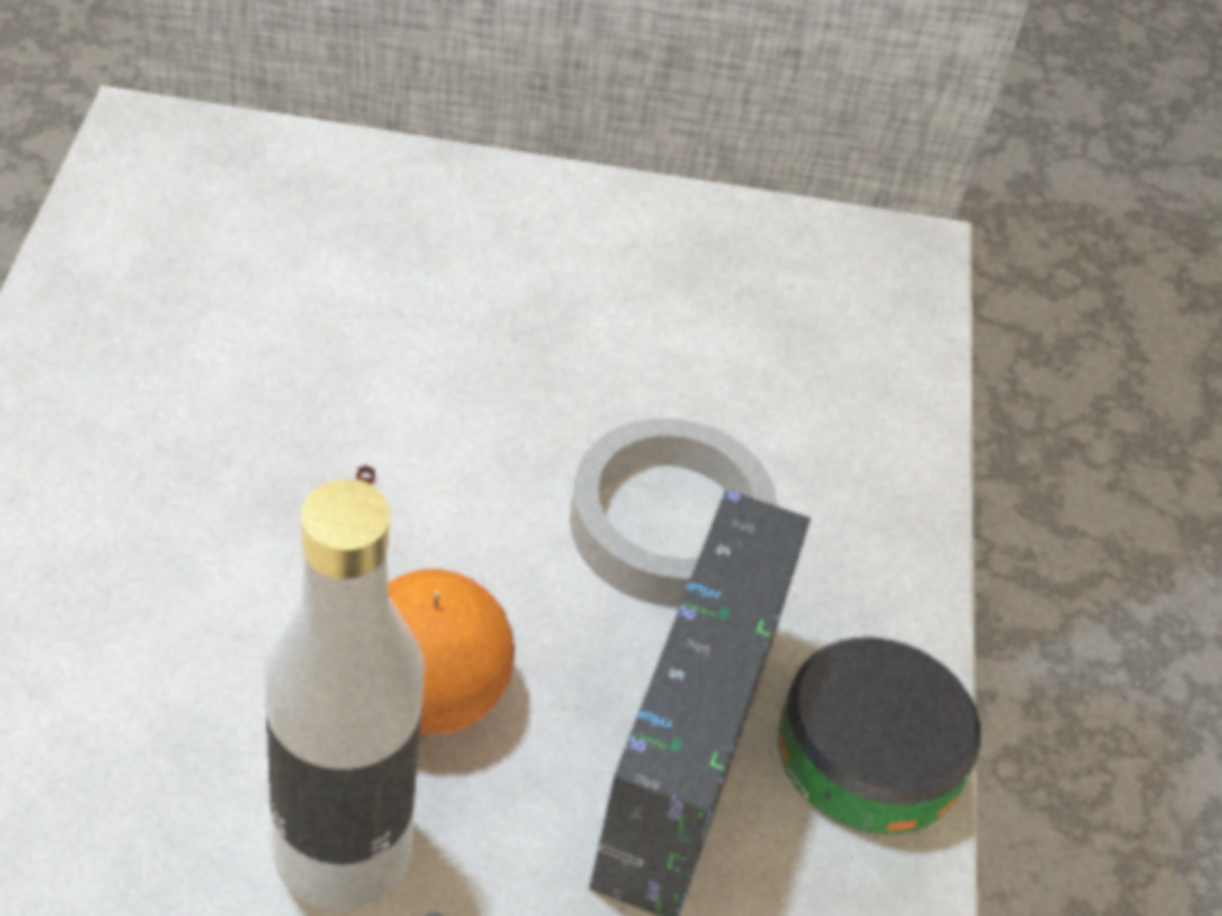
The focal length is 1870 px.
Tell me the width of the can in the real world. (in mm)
84

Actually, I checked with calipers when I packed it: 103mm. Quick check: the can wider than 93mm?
Yes.

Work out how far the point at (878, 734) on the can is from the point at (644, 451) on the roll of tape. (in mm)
241

